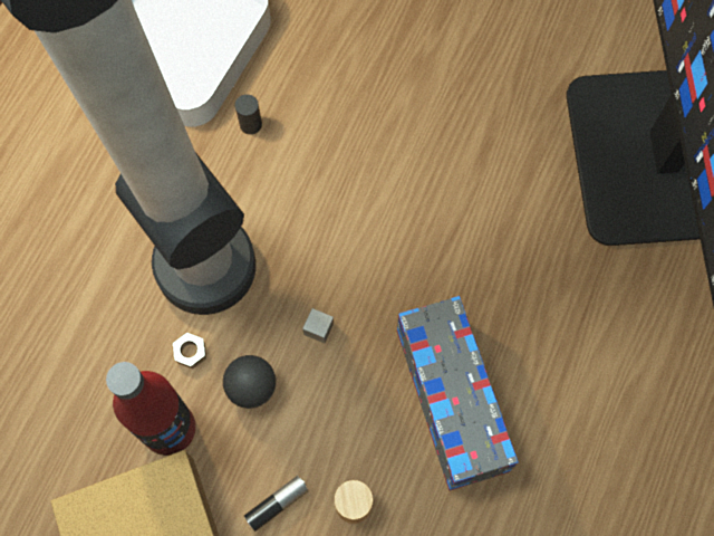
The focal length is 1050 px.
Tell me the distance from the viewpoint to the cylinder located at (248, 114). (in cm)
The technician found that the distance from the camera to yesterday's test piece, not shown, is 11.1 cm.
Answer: 121.1
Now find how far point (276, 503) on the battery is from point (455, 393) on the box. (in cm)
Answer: 22
